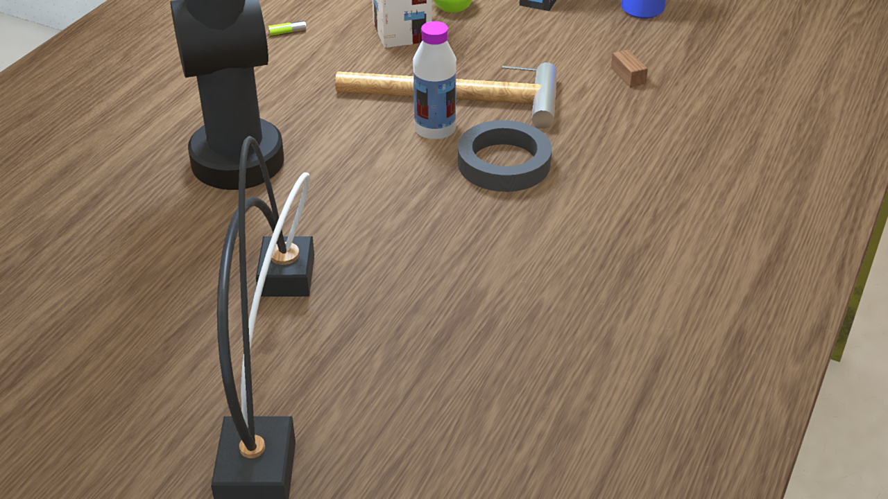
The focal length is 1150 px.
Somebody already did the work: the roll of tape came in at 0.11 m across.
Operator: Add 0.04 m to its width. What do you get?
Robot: 0.15 m
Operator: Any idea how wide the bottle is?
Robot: about 0.05 m
